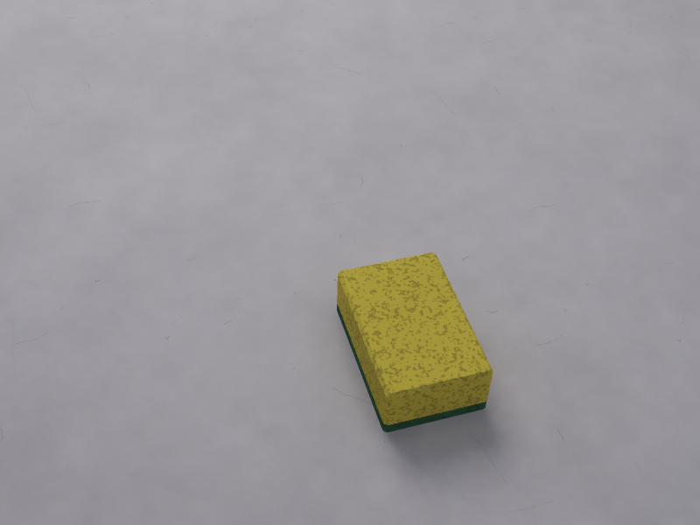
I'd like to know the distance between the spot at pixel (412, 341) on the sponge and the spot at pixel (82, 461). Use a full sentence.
The straight-line distance between the spot at pixel (412, 341) on the sponge and the spot at pixel (82, 461) is 18.7 centimeters.
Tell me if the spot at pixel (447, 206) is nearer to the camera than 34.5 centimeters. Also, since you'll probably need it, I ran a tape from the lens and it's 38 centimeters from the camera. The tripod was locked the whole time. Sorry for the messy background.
no
